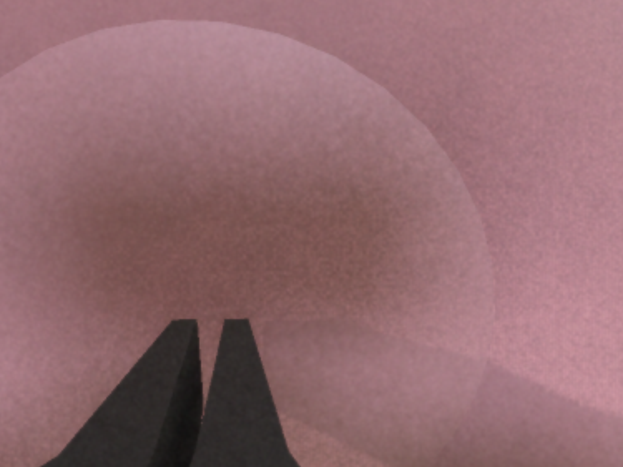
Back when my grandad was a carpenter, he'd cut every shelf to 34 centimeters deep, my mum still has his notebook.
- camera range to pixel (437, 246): 8.9 centimeters
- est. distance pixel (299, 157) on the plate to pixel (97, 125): 2.5 centimeters
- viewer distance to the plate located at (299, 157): 8.5 centimeters
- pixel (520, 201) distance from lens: 8.4 centimeters
